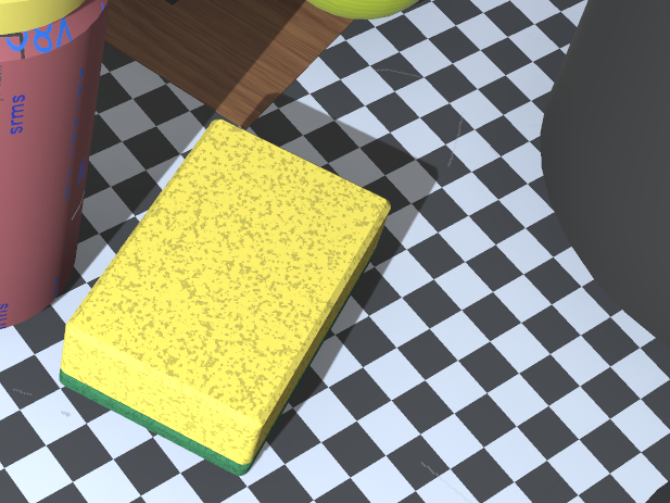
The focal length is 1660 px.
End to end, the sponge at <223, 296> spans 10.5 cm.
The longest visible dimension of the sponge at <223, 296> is 10.5 cm.
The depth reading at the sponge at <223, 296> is 51.2 cm.
